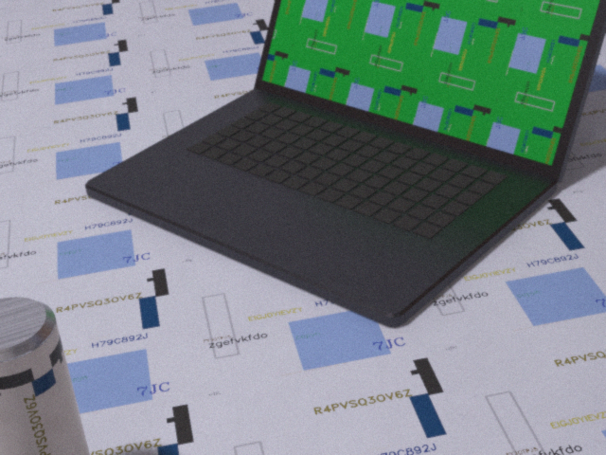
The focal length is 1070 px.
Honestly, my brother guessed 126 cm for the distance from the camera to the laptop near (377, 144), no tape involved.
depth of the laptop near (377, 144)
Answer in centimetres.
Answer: 93.6 cm
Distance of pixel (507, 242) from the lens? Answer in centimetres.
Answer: 81.5 cm
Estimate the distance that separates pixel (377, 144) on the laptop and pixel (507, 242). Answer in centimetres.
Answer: 17.3 cm
